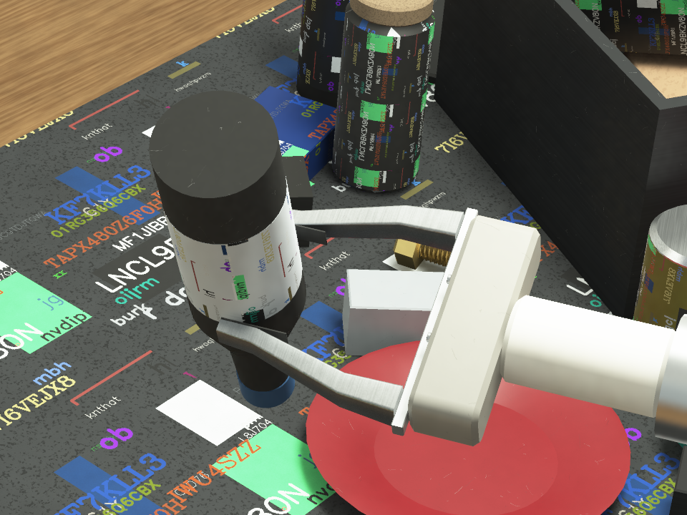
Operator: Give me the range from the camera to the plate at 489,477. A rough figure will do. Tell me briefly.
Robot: Looks like 150 centimetres.
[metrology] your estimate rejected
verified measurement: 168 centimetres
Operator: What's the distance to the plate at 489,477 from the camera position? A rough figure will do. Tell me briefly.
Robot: 168 centimetres, as you mentioned.
